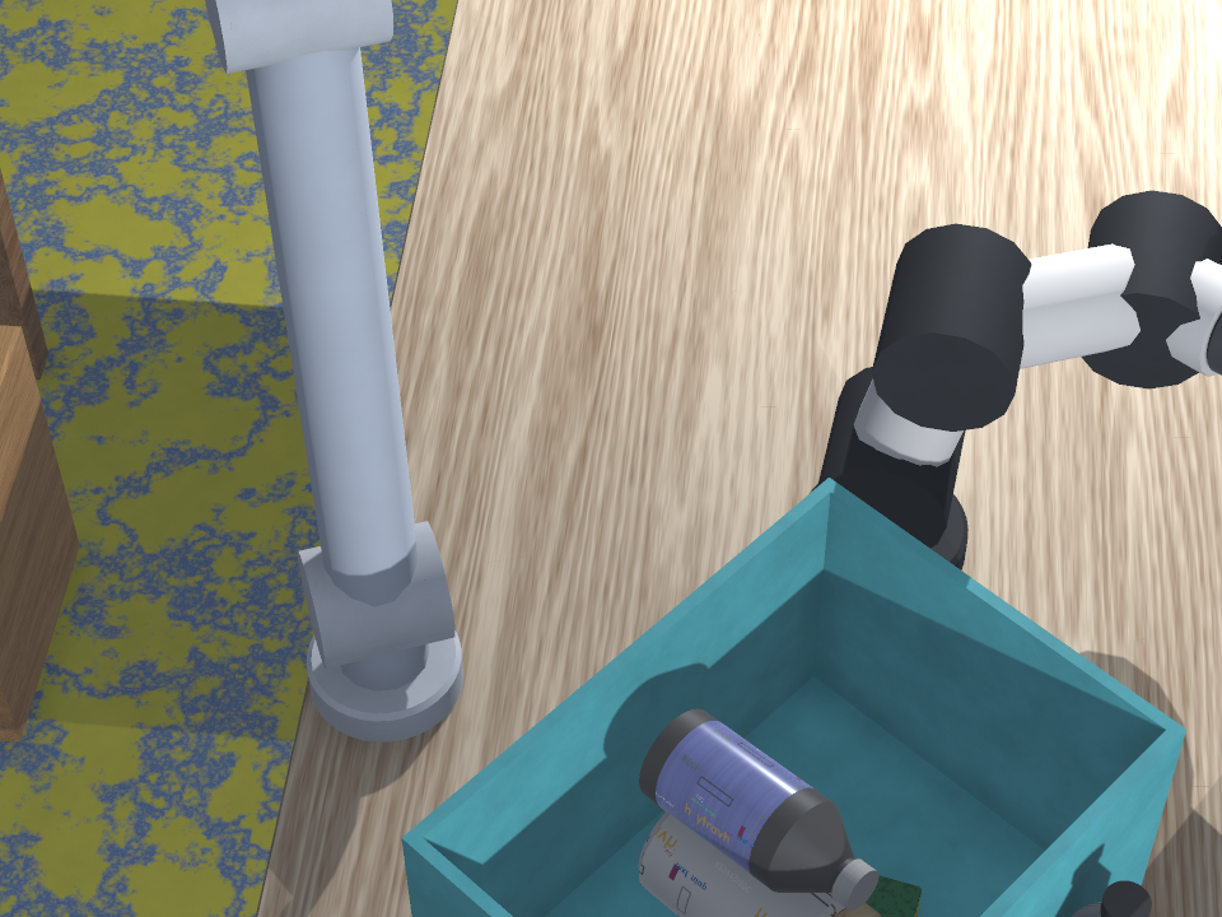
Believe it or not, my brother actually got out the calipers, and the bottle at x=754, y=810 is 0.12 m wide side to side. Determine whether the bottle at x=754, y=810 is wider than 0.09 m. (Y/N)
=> Y
